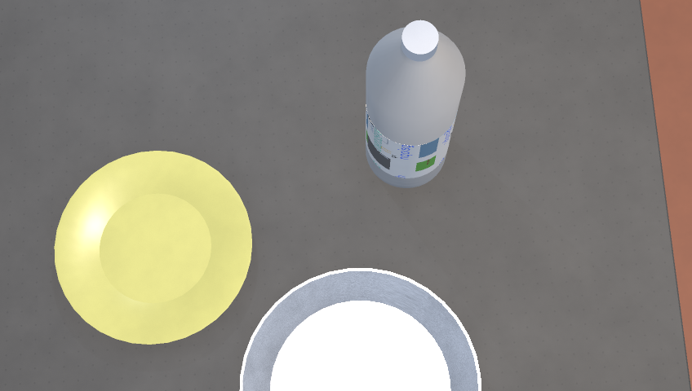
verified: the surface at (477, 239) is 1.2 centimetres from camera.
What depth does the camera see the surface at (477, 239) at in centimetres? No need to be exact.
About 117 centimetres, going by the photo. Is 1.2 centimetres a typo?

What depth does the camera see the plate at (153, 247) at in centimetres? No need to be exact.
116 centimetres.

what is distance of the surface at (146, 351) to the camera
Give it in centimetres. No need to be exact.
114 centimetres.

